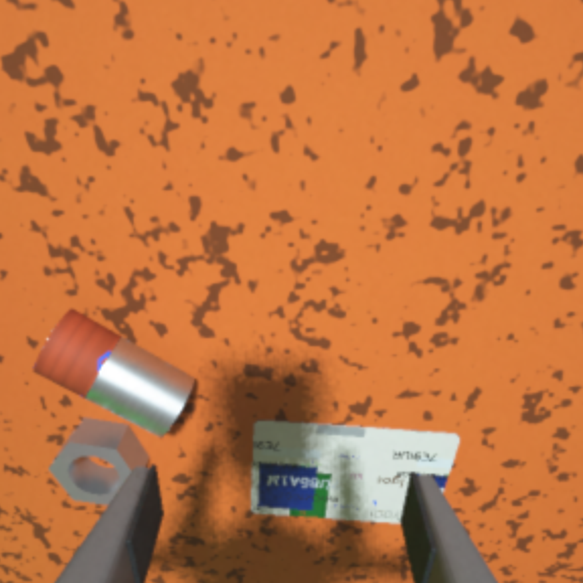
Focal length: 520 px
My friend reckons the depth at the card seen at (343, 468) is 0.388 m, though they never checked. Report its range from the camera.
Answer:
0.215 m.
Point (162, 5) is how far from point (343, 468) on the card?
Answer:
0.172 m.
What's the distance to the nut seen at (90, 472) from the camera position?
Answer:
0.212 m.
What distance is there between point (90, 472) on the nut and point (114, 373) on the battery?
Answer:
0.069 m.
